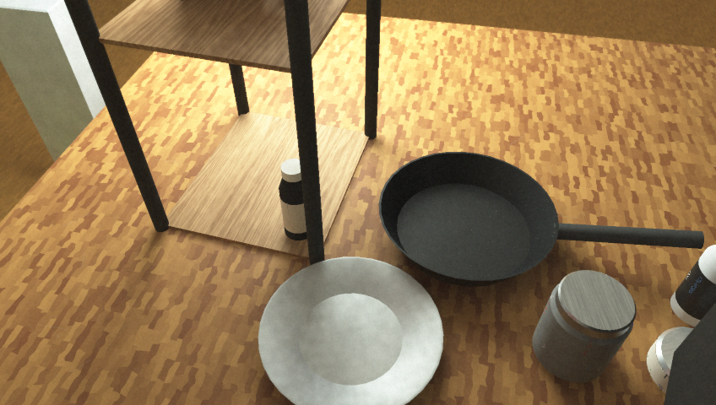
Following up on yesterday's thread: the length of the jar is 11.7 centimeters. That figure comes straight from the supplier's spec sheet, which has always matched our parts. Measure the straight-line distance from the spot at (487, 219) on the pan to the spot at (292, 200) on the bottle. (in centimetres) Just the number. 26.7
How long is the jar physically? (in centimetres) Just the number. 11.7
